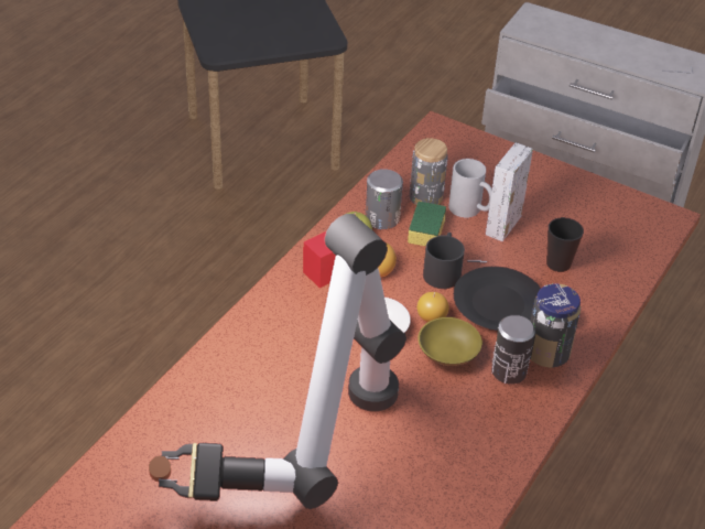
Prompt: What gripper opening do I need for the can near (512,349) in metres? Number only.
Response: 0.06

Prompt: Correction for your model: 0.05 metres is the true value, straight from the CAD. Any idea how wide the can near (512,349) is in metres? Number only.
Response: 0.05

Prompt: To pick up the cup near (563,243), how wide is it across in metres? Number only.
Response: 0.05

